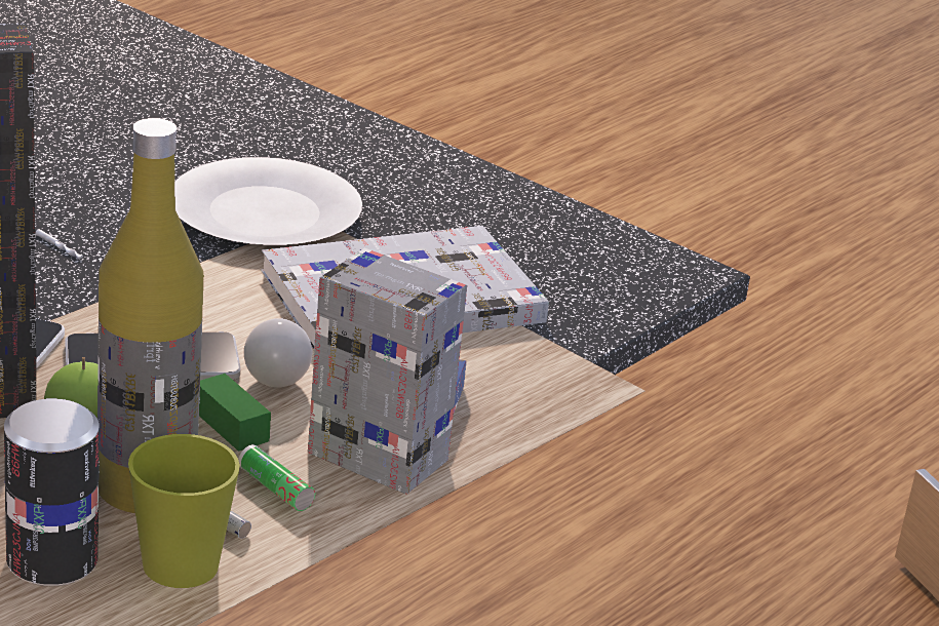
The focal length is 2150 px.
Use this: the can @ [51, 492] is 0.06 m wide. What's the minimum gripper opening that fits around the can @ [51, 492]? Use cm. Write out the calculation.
Actual size = 6.0 cm (as stated)
No estimate is needed, so the answer is 6.0 cm.
